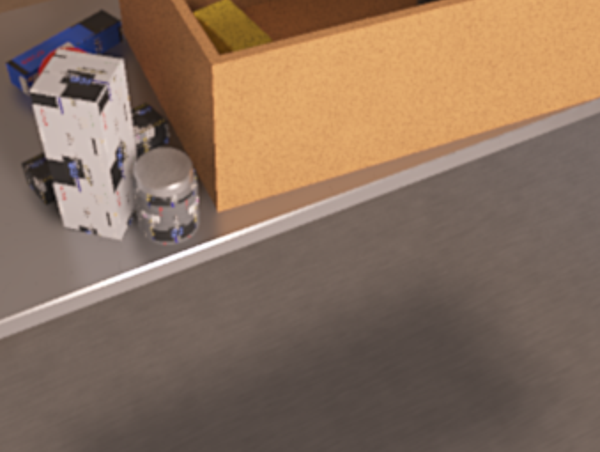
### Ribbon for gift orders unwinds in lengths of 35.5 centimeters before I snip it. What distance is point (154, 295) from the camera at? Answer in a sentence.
Point (154, 295) sits 170.8 centimeters from the camera.

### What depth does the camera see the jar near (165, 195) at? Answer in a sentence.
The camera is separated from the jar near (165, 195) by 86.8 centimeters.

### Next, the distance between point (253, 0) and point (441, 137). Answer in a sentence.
Going straight from point (253, 0) to point (441, 137) covers 40.1 centimeters.

